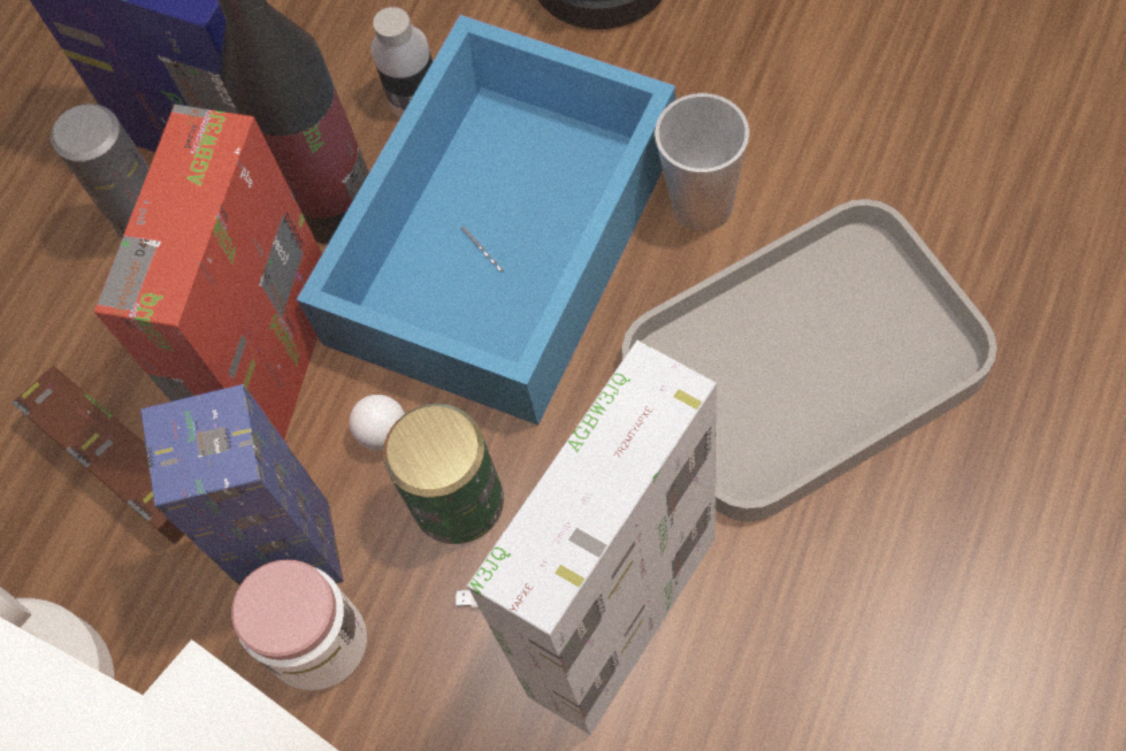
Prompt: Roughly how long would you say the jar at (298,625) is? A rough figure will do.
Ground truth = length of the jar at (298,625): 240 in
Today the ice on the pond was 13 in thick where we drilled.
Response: 240 in can't be right. It looks like about 4 in.

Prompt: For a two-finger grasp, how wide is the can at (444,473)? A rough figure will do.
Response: approximately 3 in

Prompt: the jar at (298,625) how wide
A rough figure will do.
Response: approximately 3 in

